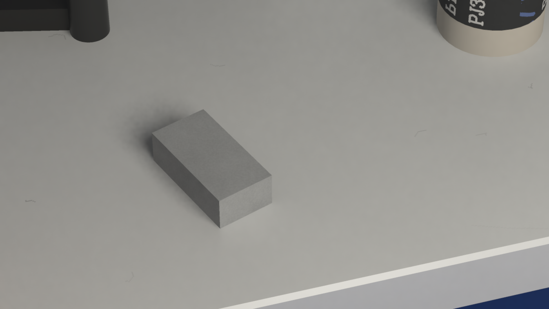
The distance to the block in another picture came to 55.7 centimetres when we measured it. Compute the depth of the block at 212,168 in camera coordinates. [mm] I'd estimate 737mm.
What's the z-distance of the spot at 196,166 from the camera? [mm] About 738mm from the camera.
